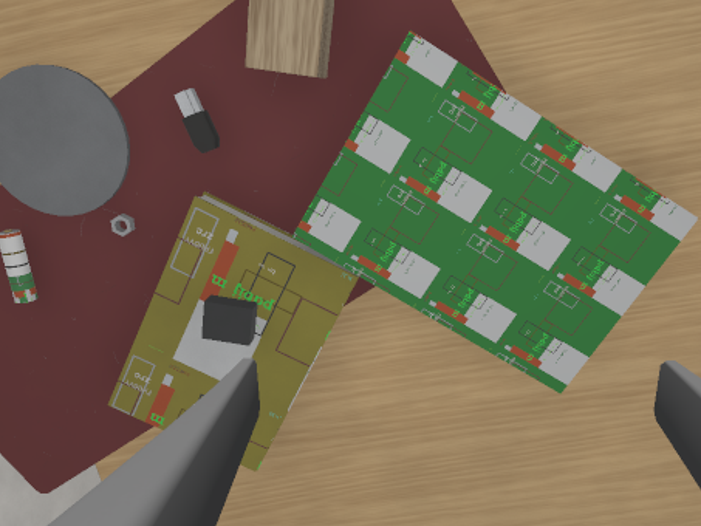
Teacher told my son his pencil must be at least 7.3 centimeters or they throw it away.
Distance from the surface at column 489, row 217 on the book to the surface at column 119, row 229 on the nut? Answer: 25.1 centimeters.
